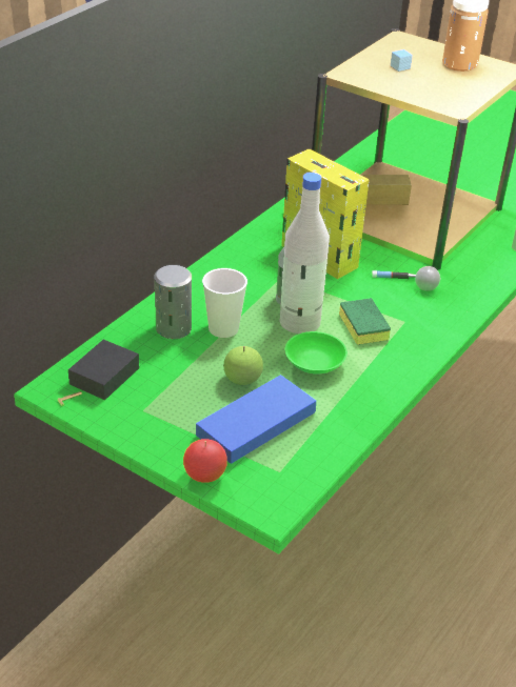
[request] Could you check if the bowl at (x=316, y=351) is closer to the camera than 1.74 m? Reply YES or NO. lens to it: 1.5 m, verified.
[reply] YES.
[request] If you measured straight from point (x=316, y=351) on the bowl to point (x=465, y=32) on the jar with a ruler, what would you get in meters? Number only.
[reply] 0.54
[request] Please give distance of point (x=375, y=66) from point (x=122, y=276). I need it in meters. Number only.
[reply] 0.53
